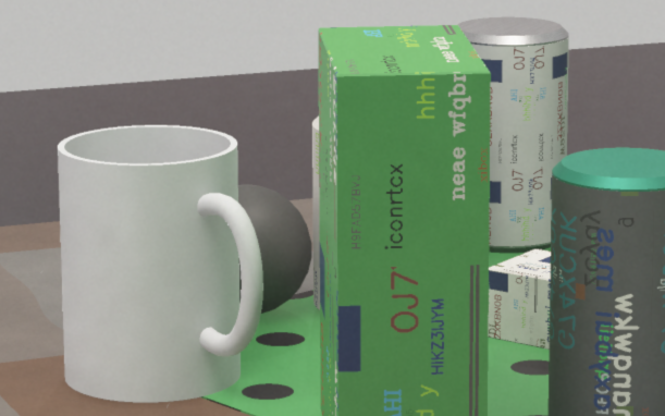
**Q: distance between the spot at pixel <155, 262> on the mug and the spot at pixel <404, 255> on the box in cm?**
Somewhere around 16.5cm.

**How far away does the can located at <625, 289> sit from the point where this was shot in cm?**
117.7cm.

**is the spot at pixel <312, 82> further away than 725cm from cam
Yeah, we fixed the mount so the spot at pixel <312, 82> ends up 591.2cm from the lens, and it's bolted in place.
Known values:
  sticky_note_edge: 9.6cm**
No.

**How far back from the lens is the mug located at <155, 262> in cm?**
The camera is 125cm from the mug located at <155, 262>.

